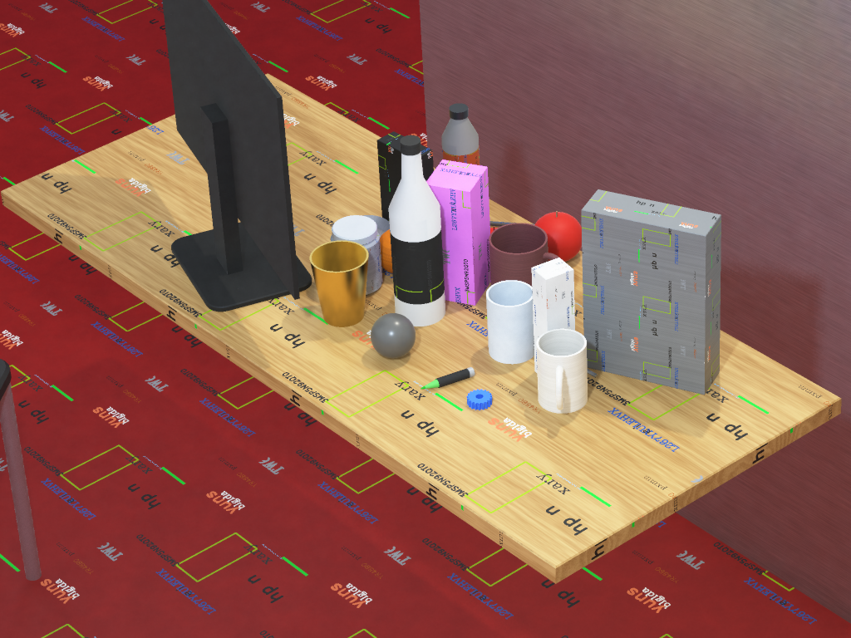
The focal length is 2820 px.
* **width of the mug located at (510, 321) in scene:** 0.2 feet
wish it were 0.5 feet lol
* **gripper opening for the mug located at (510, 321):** 0.2 feet
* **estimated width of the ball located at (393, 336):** 0.2 feet
